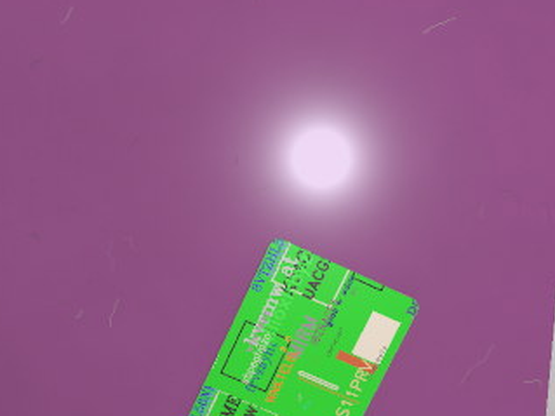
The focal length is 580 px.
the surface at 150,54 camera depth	19 cm
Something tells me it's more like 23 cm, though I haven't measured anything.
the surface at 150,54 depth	19 cm
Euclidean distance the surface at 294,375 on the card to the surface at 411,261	6 cm
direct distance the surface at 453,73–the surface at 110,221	12 cm
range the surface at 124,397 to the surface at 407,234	11 cm
